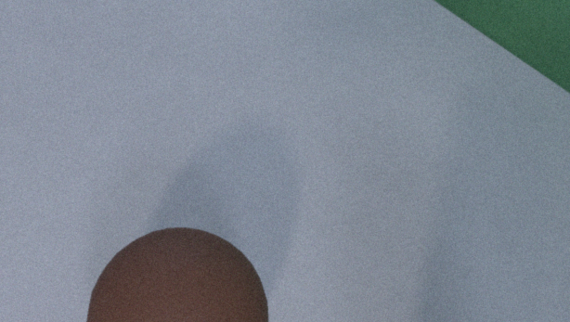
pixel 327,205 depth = 32.8cm
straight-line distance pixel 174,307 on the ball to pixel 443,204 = 22.4cm
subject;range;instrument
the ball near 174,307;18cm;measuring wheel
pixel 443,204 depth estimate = 35.8cm
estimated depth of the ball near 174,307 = 18cm
